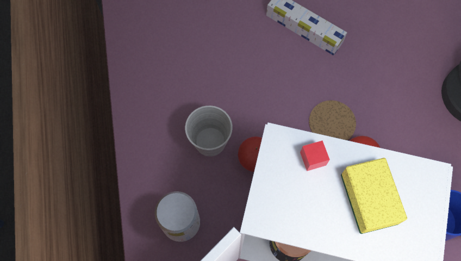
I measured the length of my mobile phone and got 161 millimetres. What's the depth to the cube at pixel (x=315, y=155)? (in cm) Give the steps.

Physical span ≈ 3.3 cm
Endpoints: (303, 159), (326, 151)
Span in the image = √((326 − 303)² + (159 − 151)²) = 24 px
Focal length ≈ 530 px
Depth = focal length × physical span ÷ span in the image = 530 × 3.3 ÷ 24 = 72.9 cm
